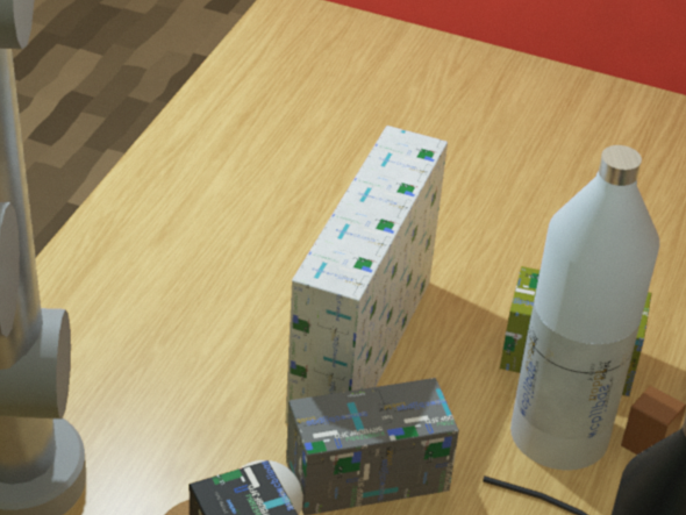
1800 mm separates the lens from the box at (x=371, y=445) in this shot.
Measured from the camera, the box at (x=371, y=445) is 1800 mm away.
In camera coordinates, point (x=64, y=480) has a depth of 1809 mm.
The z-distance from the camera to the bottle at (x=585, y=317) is 1766 mm.
